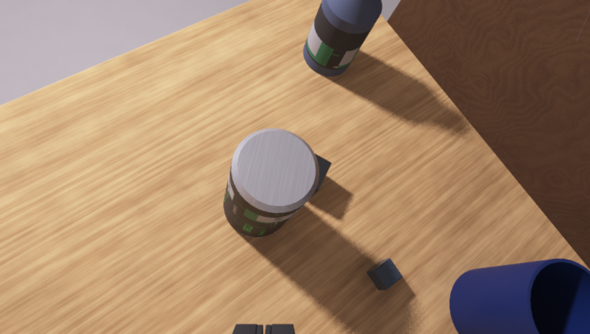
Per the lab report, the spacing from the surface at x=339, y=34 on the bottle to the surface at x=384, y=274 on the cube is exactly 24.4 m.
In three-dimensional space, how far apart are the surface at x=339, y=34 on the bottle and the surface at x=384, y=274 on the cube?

About 24.4cm, going by the photo. Is 24.4 m a typo?

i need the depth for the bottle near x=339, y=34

39.7cm

